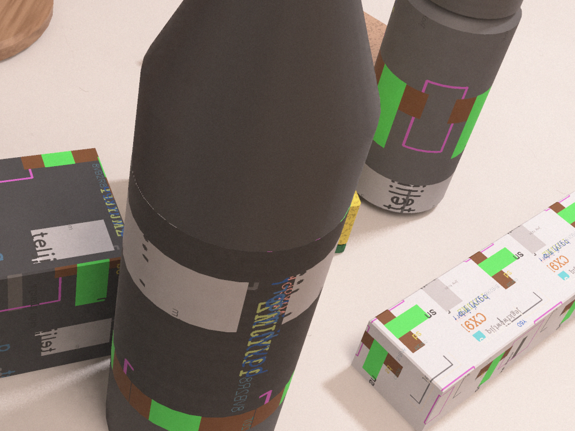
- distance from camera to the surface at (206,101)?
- 10.6 in
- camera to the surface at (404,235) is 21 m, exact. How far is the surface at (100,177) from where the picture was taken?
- 16.6 in
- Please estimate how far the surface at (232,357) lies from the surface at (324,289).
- 6.4 in
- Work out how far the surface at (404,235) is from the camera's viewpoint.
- I think there's been a mix-up: it looks like 21 in, not 21 m.
